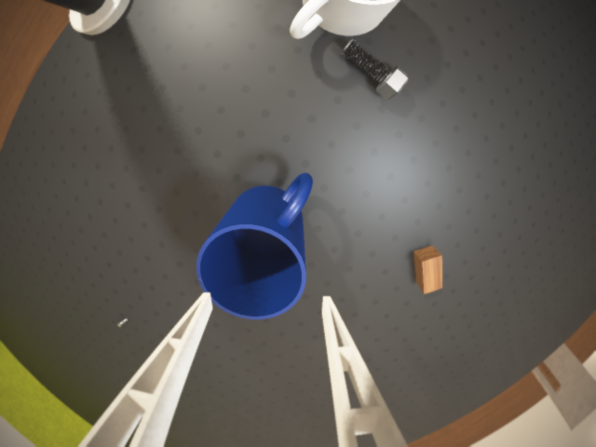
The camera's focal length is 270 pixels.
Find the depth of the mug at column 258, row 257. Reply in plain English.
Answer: The distance between the lens and the mug at column 258, row 257 is 29.9 centimeters.
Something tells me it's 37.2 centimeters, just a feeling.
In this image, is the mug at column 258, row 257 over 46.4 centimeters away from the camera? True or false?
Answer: false
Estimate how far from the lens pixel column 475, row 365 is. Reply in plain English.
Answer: The camera depth at pixel column 475, row 365 is 40.6 centimeters.
